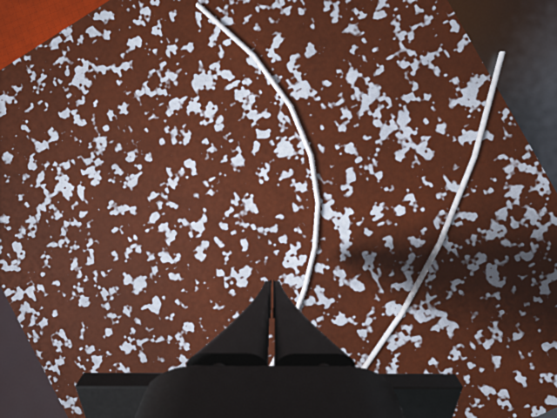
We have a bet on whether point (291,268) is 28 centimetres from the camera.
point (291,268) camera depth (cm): 20.7
